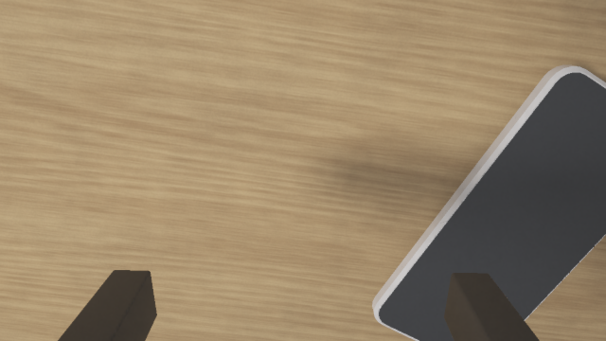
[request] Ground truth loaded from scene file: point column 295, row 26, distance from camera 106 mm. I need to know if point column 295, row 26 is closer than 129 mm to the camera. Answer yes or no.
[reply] yes
